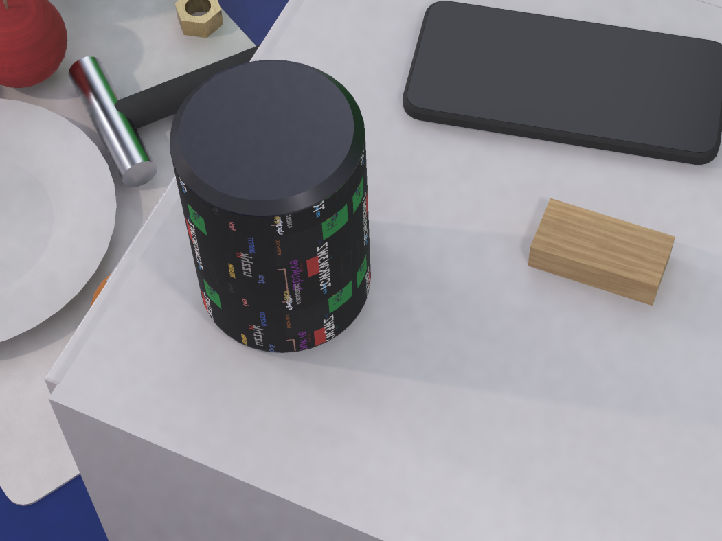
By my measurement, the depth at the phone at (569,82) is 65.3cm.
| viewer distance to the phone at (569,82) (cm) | 65.3 |
